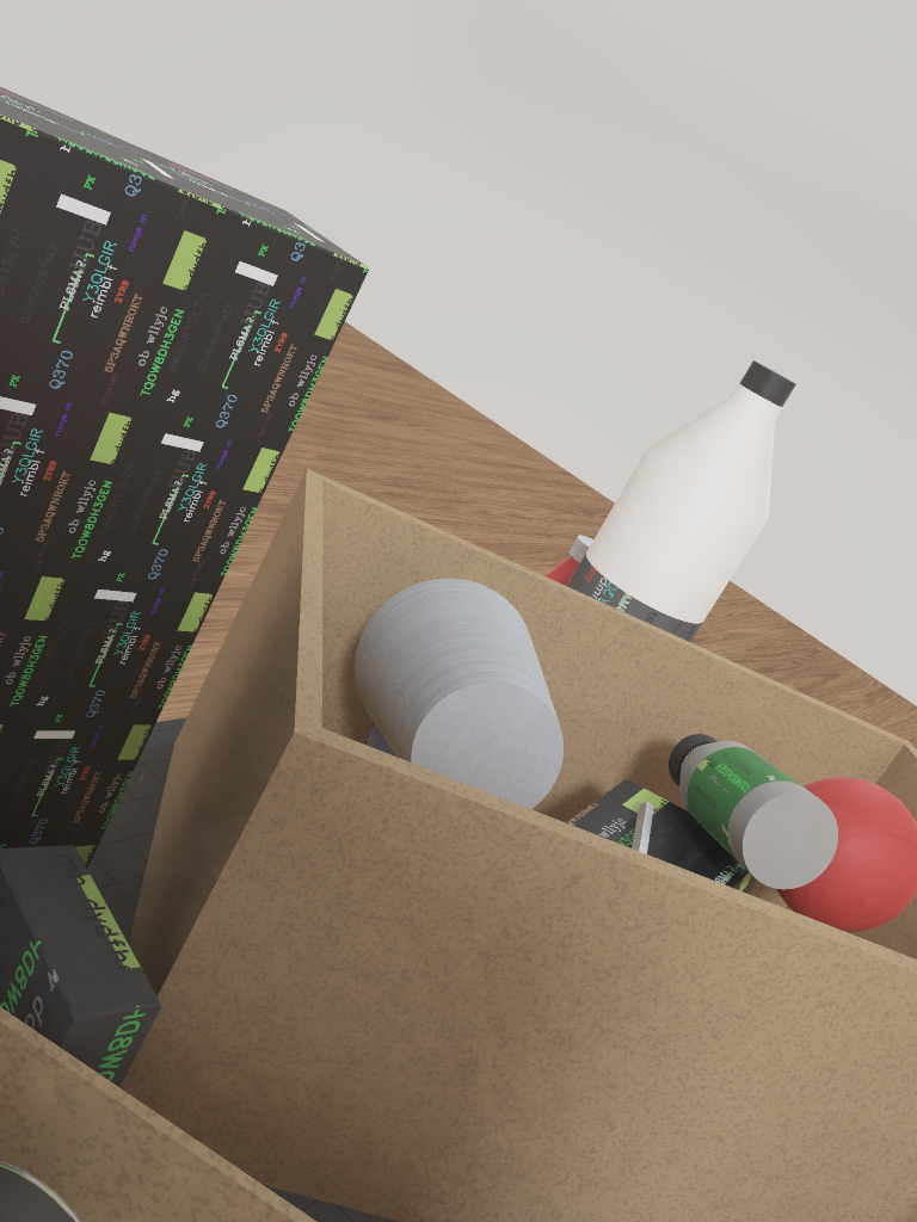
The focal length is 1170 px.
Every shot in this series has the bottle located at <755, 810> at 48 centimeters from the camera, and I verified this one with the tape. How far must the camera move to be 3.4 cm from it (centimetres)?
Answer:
That comes to 44.6 cm.
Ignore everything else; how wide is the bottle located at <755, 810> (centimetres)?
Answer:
4 cm wide.
